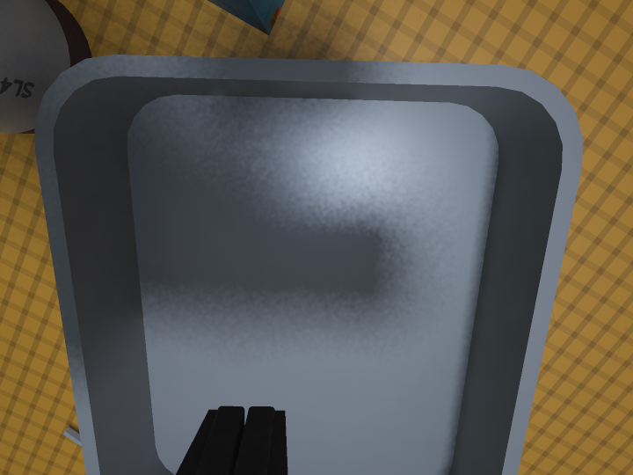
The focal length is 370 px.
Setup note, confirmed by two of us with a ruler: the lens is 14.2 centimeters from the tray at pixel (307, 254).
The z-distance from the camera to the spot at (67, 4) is 12.5 centimeters.
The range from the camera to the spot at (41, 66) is 10.8 centimeters.
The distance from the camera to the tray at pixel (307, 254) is 14.2 centimeters.
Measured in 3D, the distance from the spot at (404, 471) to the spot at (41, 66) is 20.6 centimeters.
